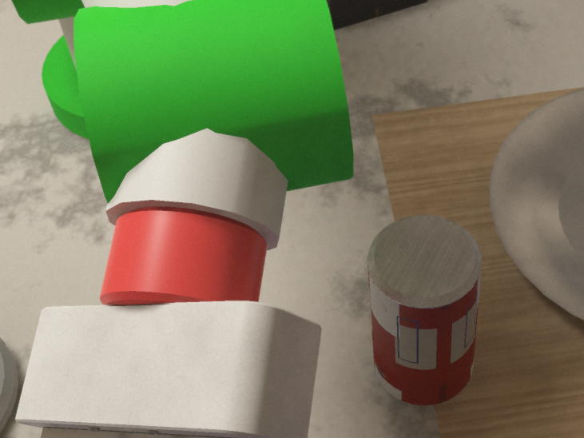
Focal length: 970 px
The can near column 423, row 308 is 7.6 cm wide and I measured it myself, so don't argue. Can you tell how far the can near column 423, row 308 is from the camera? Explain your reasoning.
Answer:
Physical size ~ 7.6 cm, as given
Endpoints: (371, 310), (477, 310)
Apparent size = 477 - 371 = 106 px
Depth = focal length * physical size / apparent size = 970 * 7.6 / 106 = 69.5 cm
